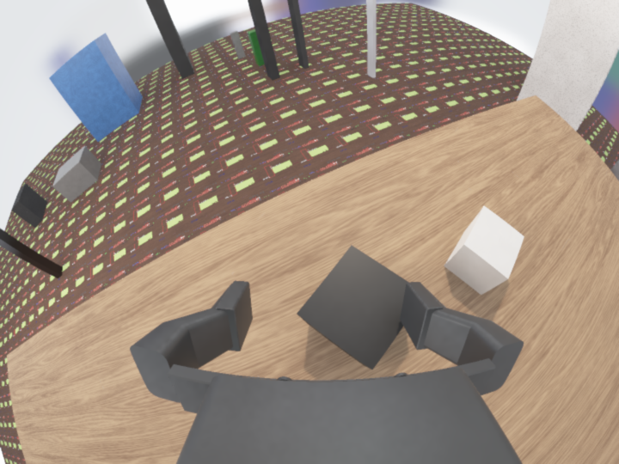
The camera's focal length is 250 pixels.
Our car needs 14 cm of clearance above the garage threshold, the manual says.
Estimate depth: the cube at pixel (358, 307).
15.5 cm
